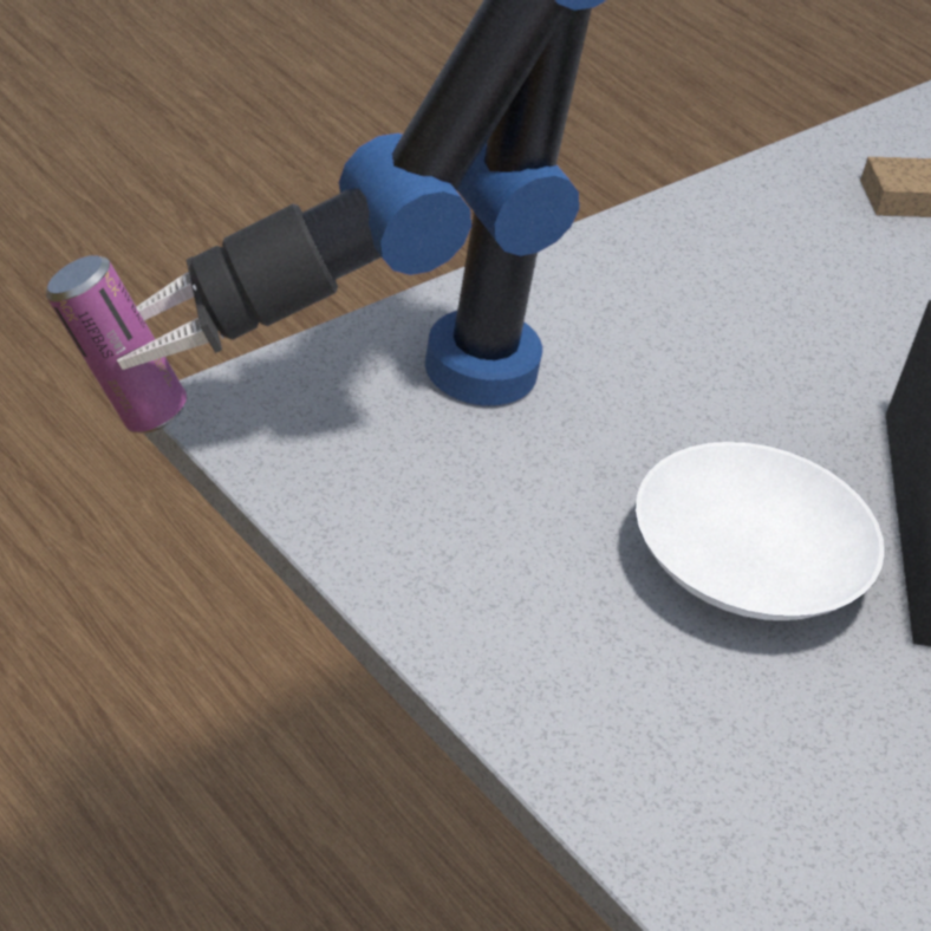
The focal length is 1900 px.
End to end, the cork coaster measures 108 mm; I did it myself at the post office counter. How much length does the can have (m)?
0.14 m.
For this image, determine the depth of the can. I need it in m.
1.38 m.
